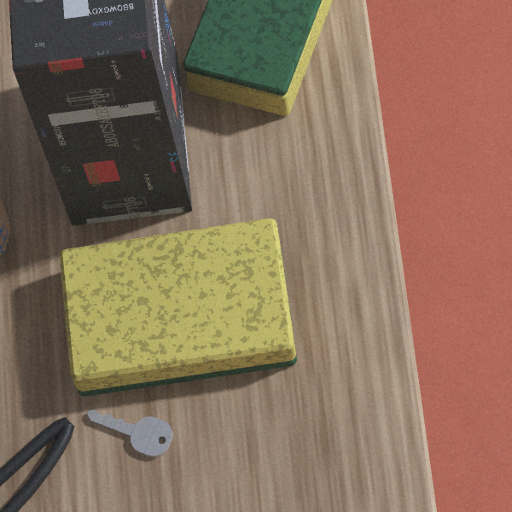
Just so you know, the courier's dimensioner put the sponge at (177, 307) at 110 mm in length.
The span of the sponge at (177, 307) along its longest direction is 110 mm.
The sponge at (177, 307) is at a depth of 1073 mm.
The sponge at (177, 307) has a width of 74 mm.
